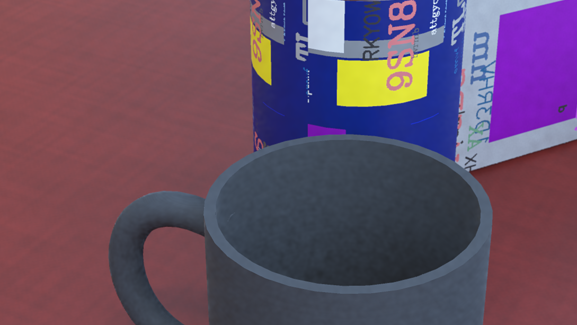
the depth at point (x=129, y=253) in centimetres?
35.1 cm from the camera.
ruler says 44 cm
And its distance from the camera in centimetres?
No need to estimate: it's 44 cm.
